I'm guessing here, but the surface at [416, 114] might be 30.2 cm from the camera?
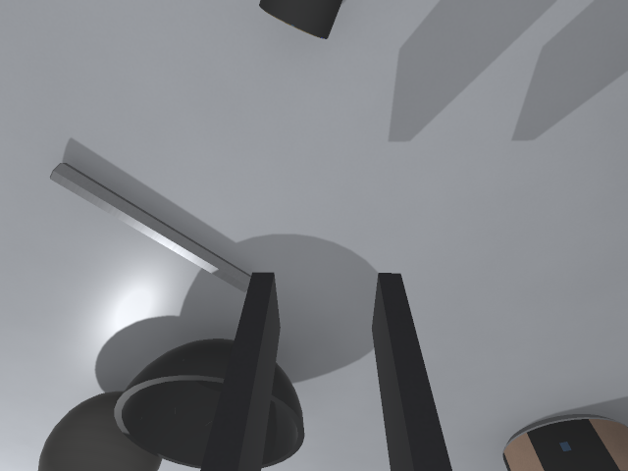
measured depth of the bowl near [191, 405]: 18.6 cm.
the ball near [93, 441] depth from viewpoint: 16 cm.
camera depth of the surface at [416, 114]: 10.7 cm.
